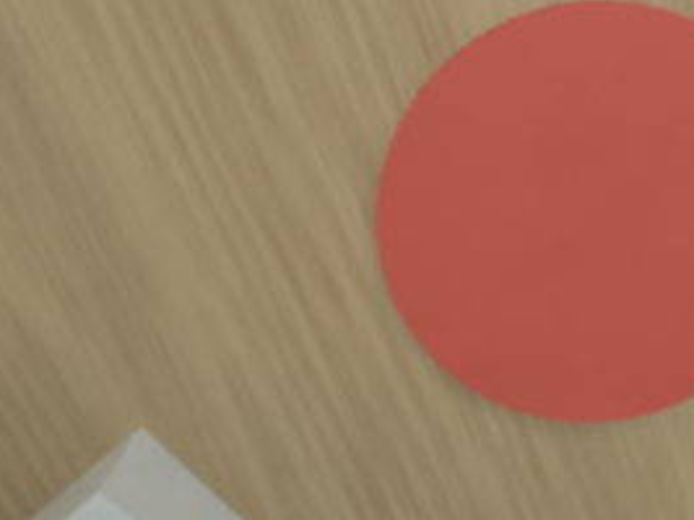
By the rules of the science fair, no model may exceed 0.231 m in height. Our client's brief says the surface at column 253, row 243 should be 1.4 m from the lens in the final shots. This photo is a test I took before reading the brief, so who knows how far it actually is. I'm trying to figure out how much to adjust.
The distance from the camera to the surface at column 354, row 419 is 0.277 m.
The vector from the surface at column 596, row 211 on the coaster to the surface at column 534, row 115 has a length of 0.027 m.
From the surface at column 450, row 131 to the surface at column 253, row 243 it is 0.056 m.
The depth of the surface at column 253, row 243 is 0.264 m.
